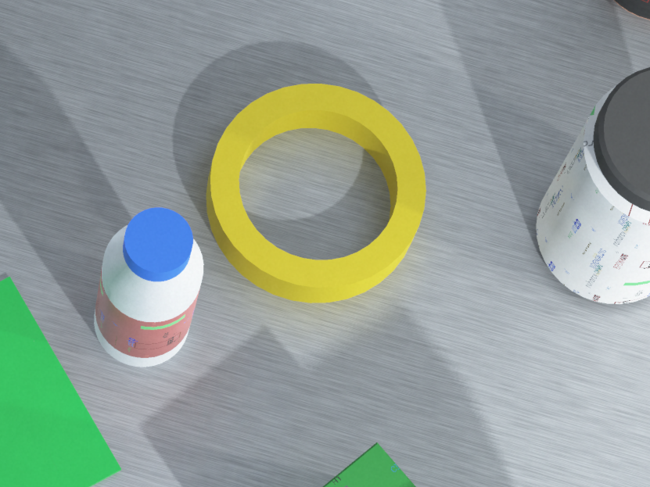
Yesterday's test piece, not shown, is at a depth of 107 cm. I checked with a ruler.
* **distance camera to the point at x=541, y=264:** 143 cm.
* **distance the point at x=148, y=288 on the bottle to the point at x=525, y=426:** 21 cm.
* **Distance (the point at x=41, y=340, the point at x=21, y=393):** 3 cm.
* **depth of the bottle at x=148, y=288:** 130 cm.
